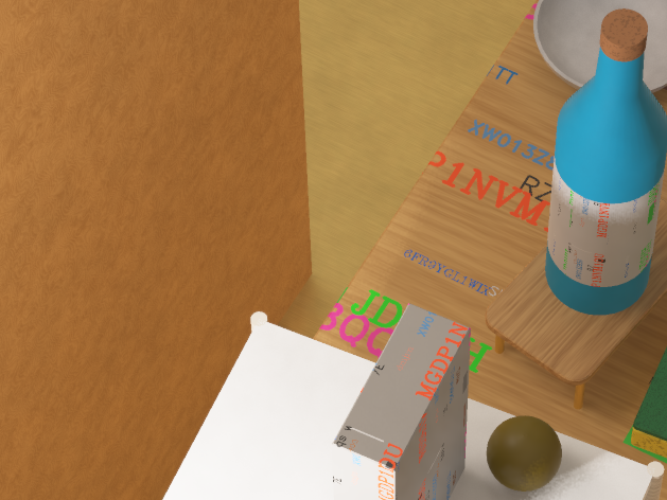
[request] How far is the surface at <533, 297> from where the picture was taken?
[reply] The depth is 2.06 m.
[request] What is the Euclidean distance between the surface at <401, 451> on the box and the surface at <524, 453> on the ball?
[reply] That's roughly 0.16 m.
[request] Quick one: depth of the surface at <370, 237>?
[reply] Depth: 3.02 m.
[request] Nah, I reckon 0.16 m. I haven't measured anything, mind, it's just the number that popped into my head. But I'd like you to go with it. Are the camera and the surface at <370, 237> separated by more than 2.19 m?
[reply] Yes
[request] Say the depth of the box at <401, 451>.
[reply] Around 1.55 m.
